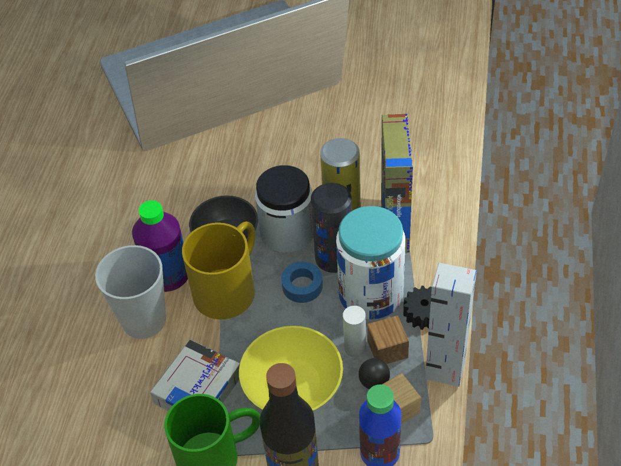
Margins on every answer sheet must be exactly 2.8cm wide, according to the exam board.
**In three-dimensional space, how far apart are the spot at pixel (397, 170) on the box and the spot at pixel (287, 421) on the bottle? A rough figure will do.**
37cm

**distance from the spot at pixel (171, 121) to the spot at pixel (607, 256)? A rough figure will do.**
106cm

